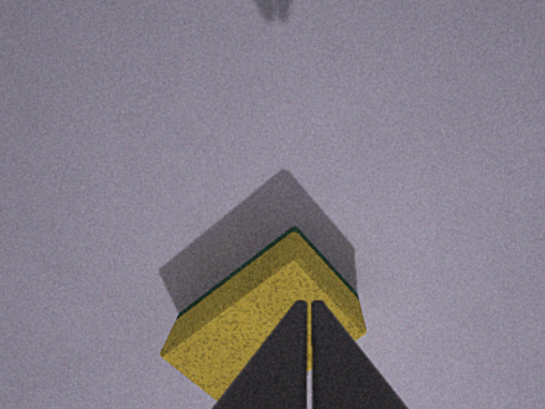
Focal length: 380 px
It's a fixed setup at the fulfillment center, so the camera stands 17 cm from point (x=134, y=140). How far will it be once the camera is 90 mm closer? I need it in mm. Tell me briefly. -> Going by the figure you gave, it's 80 mm.
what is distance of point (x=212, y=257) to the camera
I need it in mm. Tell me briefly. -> 187 mm.
